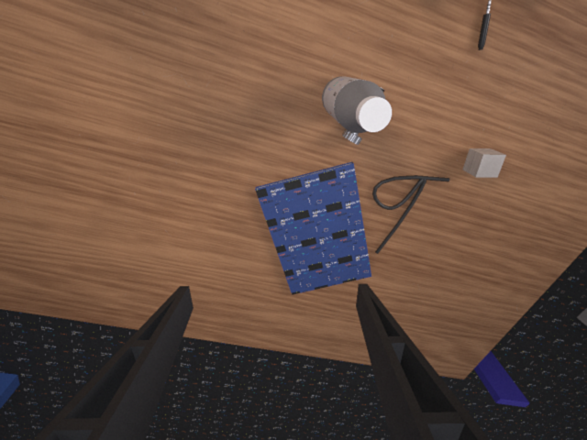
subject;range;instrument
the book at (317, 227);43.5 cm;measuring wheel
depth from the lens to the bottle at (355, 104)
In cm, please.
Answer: 24.4 cm.
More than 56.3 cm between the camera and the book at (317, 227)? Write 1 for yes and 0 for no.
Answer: 0
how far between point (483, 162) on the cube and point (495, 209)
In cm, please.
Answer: 11.3 cm.
